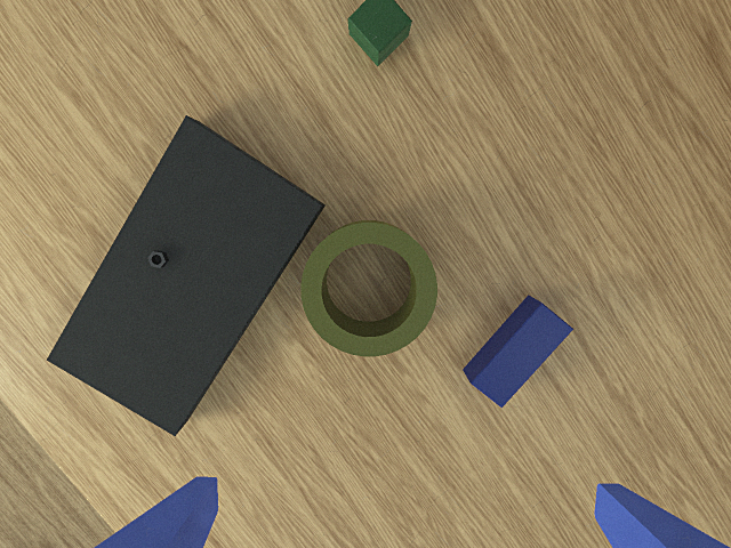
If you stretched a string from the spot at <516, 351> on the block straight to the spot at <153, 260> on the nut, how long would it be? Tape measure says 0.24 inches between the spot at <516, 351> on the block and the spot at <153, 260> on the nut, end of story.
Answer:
I think there's been a mix-up: it looks like 12.3 inches, not 0.24 inches.
